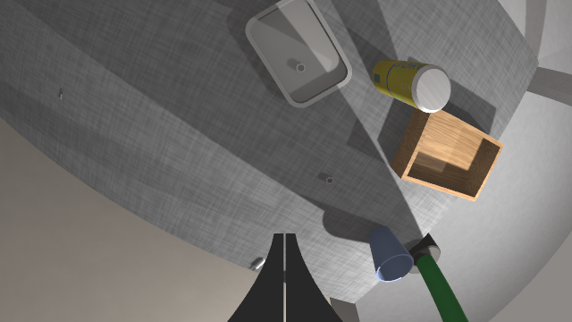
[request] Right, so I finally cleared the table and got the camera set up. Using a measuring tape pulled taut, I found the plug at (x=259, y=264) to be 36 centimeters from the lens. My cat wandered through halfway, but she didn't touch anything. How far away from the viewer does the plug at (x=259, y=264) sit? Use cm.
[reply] 36 centimetres
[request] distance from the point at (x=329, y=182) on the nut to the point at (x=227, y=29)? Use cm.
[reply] around 21.1 centimetres
